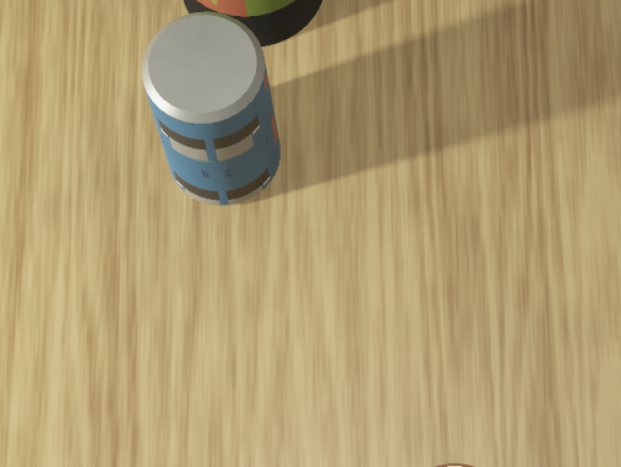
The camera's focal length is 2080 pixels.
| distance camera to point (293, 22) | 124.2 cm |
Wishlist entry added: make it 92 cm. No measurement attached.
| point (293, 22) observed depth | 124.2 cm |
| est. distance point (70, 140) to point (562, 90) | 29.3 cm |
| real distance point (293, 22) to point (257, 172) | 10.6 cm |
